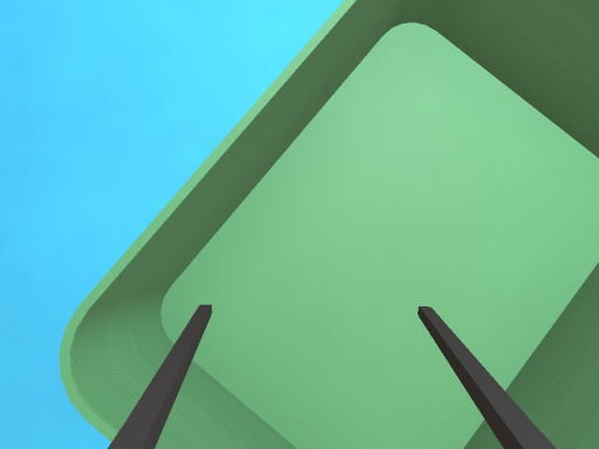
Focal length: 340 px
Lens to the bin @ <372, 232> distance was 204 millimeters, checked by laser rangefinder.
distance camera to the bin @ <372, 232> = 204 millimeters
